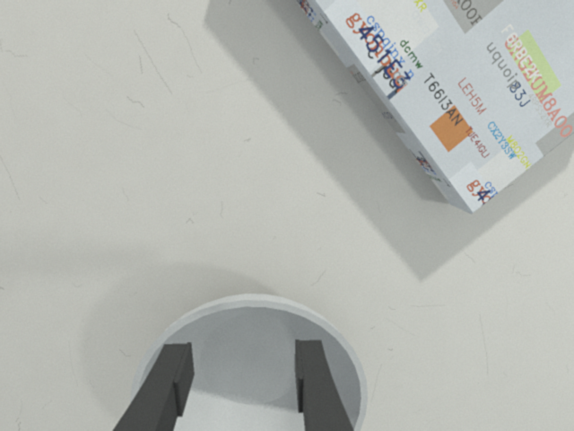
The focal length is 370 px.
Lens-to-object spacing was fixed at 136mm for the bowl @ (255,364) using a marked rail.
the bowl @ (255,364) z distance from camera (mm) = 136
